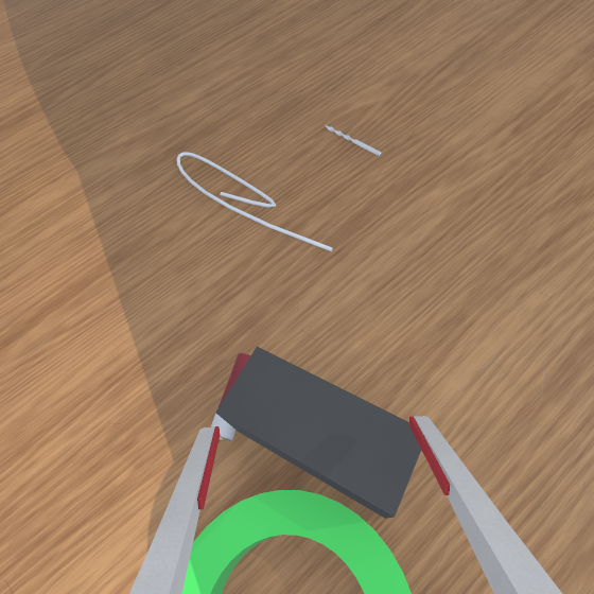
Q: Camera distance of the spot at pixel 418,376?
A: 251 mm from the camera.
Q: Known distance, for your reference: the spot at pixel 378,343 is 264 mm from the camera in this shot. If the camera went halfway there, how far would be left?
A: It works out to 132 mm.
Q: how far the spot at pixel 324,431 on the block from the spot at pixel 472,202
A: 212 mm
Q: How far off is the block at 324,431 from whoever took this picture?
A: Depth: 194 mm.
